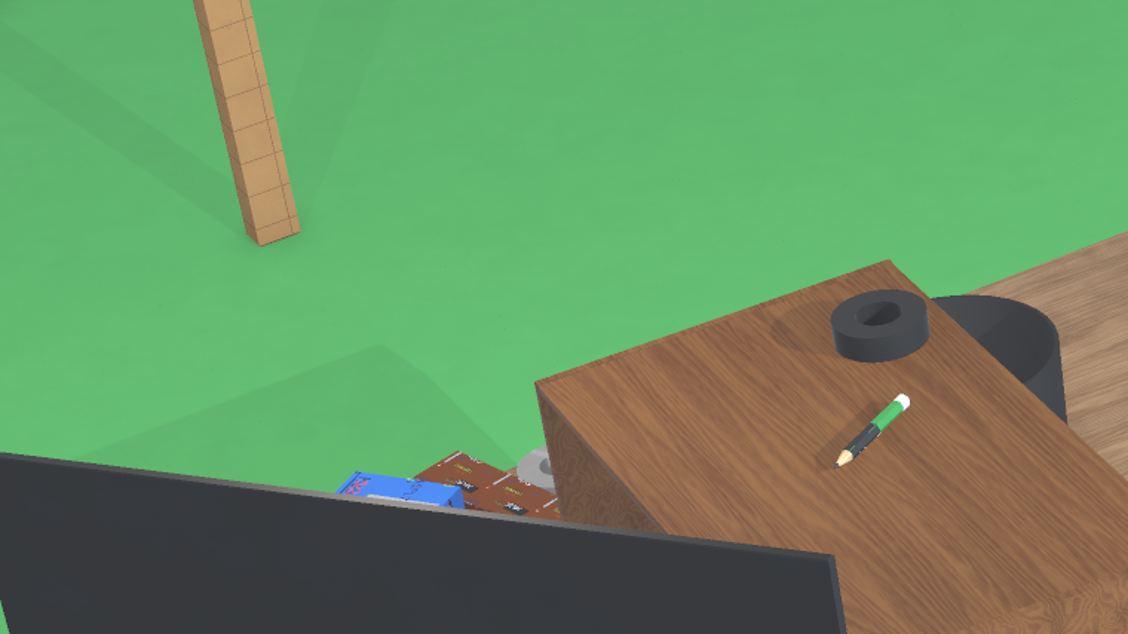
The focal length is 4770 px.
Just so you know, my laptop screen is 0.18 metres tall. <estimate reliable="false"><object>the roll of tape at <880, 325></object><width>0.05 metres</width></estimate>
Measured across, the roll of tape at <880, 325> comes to 0.06 metres.
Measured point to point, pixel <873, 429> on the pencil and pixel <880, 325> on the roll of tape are 0.12 metres apart.
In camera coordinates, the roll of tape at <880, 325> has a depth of 3.2 metres.
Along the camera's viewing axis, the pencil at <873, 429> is 3.11 metres out.
